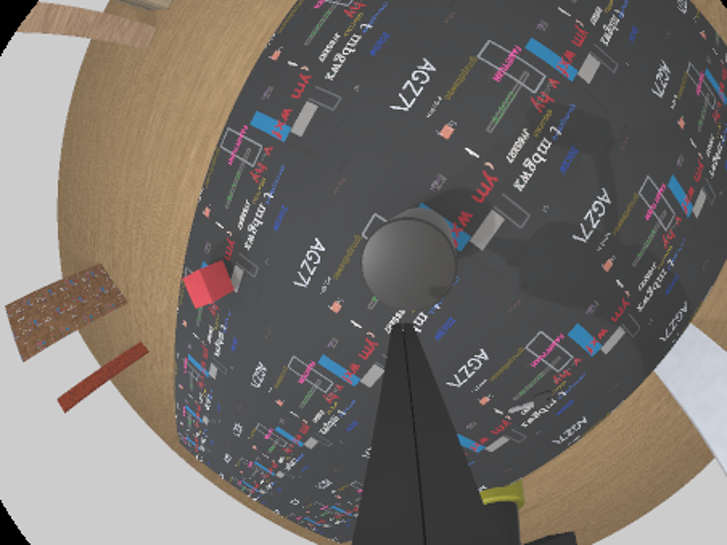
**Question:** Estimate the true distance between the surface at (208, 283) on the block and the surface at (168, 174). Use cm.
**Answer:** 148.8

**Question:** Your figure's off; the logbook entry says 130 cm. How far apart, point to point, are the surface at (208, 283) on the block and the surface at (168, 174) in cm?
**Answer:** 130

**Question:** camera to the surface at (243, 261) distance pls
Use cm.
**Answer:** 23.7

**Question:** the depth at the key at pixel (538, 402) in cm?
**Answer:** 19.5

